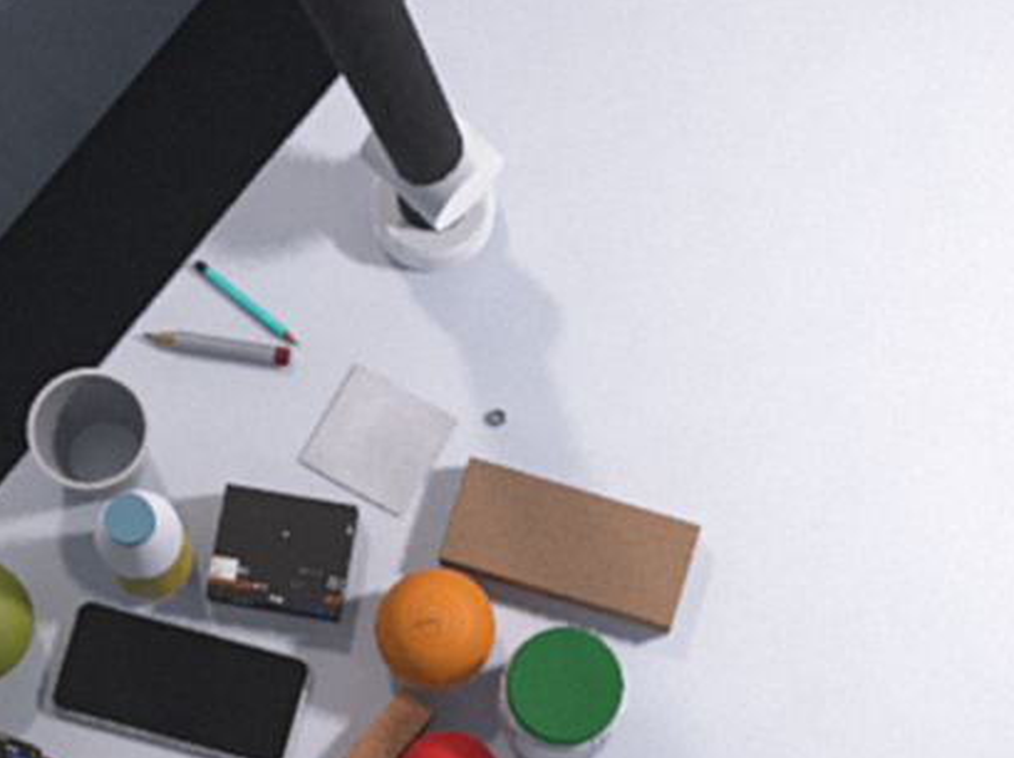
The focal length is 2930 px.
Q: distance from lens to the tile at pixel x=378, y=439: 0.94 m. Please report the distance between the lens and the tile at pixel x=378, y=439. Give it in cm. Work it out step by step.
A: Depth = 94.0 cm (given)
There's nothing to calculate: the depth is 94.0 cm.
